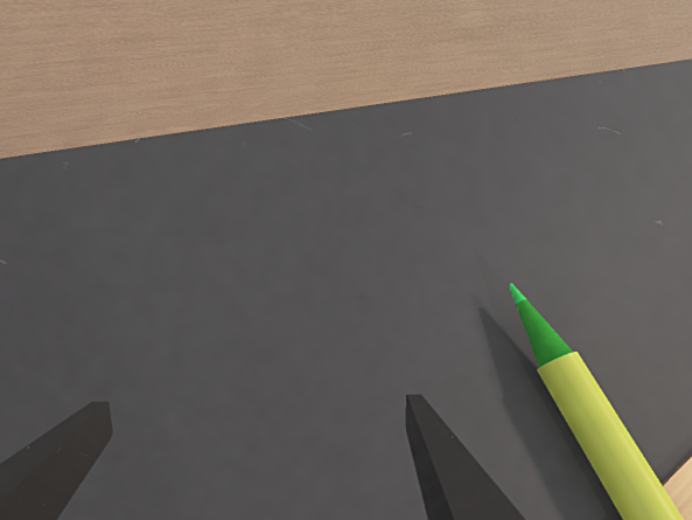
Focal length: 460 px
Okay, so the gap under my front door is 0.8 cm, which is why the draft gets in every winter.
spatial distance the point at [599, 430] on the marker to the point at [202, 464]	15.4 cm.
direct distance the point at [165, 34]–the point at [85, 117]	52.6 cm.
